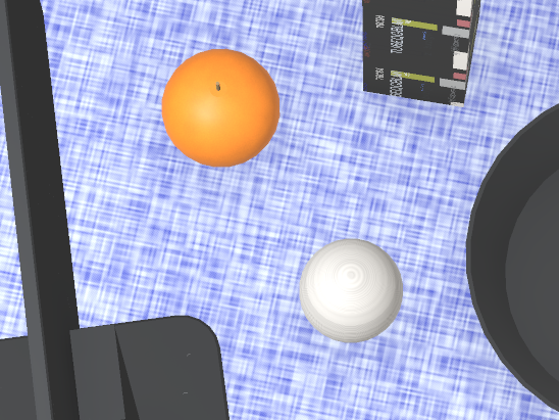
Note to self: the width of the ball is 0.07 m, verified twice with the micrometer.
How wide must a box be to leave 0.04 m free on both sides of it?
0.15 m
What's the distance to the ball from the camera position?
2.2 m
